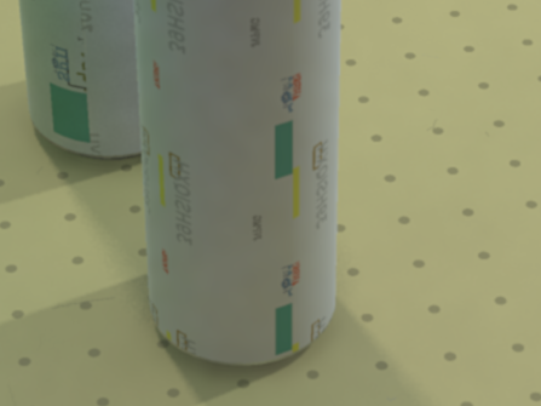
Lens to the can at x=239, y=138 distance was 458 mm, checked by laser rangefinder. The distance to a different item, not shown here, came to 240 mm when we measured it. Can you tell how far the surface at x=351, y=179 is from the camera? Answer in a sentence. Along the camera's viewing axis, the surface at x=351, y=179 is 549 mm out.
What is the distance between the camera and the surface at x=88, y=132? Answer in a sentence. The depth of the surface at x=88, y=132 is 546 mm.
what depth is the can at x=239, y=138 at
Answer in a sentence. The distance between the lens and the can at x=239, y=138 is 458 mm.
